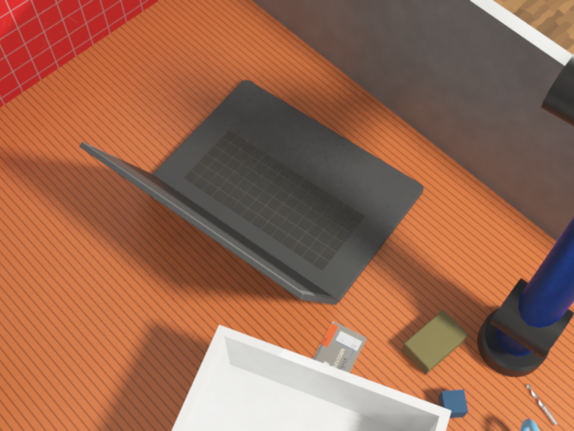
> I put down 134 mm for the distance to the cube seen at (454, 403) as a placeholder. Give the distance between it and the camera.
1019 mm.
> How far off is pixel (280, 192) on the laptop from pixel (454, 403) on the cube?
400 mm.
